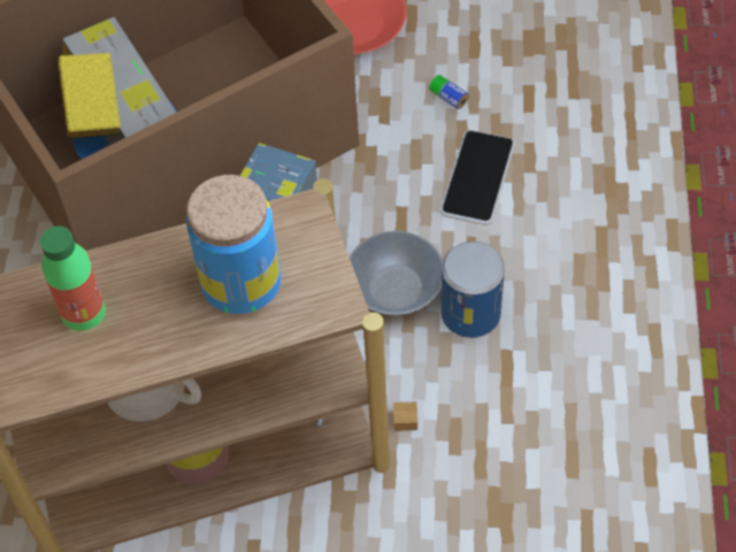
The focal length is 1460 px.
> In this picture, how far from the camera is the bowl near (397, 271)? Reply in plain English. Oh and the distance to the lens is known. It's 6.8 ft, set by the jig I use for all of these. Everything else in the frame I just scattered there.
The camera is 6.8 ft from the bowl near (397, 271).
